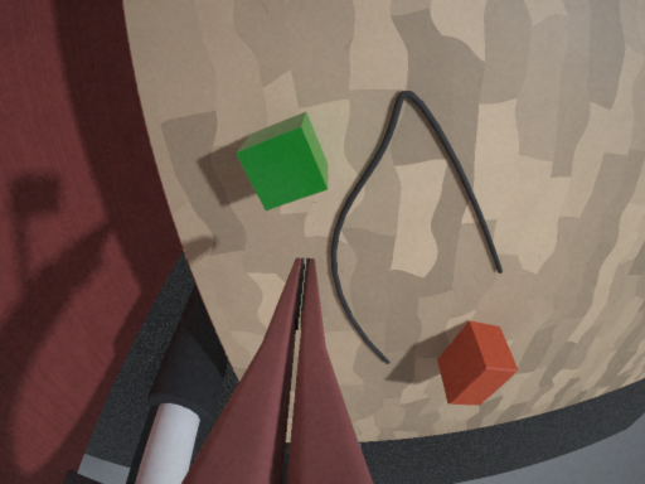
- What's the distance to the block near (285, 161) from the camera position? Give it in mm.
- I'd say 161 mm.
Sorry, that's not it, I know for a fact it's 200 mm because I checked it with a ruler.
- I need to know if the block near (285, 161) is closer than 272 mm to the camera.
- yes
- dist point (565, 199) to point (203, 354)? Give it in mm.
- Straight line: 532 mm.
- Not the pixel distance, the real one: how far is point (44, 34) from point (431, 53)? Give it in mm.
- It comes to 742 mm.
